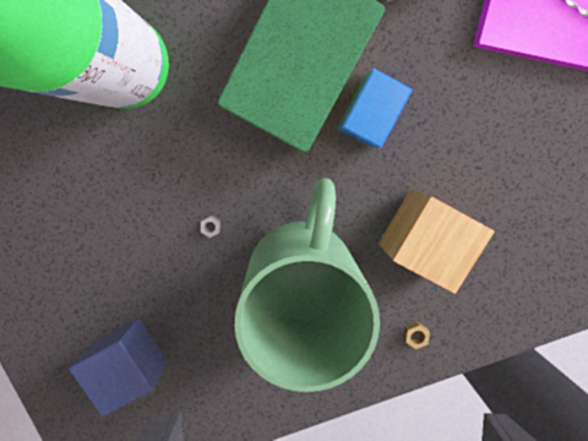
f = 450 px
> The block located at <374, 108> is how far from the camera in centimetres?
28.6 cm.
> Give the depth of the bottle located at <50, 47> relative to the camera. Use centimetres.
16.8 cm.
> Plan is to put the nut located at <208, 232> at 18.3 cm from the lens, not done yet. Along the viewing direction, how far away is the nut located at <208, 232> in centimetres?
32 cm.
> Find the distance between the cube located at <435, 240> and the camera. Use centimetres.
28.3 cm.
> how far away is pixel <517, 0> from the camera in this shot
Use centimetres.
29.9 cm.
